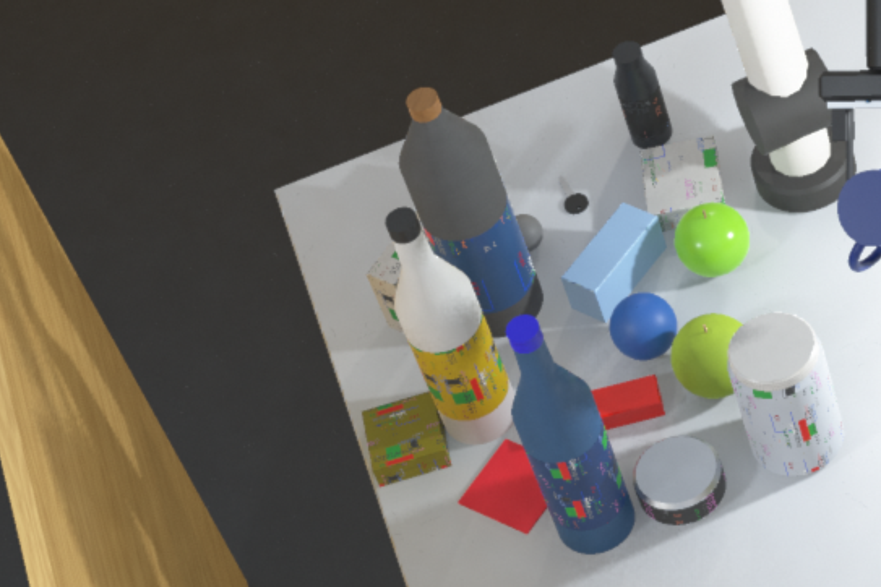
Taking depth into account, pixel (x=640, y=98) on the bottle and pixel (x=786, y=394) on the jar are 0.47 m apart.
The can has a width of 0.08 m.
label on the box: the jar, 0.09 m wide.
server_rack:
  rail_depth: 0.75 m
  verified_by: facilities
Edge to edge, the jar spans 0.09 m.
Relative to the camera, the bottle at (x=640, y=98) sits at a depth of 3.29 m.
